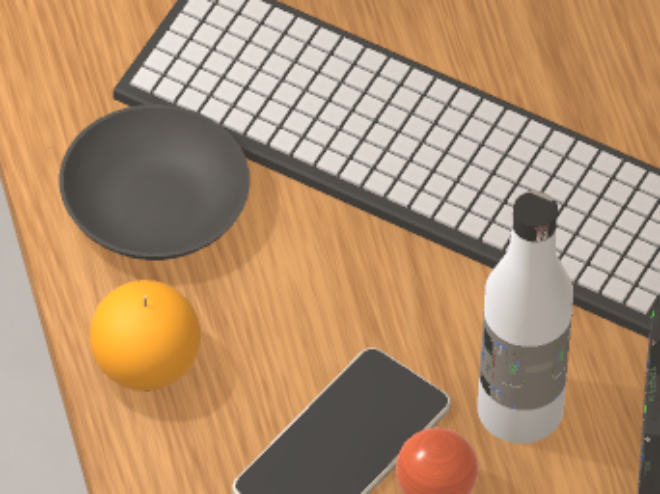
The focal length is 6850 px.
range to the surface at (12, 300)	5.64 metres.
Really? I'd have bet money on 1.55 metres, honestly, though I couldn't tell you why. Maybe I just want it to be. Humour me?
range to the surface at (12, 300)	5.64 metres.
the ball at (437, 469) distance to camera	4.67 metres.
